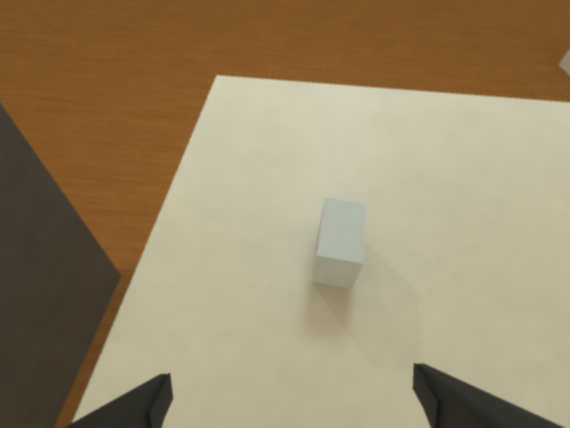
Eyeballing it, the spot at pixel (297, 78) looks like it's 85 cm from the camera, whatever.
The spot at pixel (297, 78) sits 175.5 cm from the camera.
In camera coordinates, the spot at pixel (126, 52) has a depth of 185.7 cm.
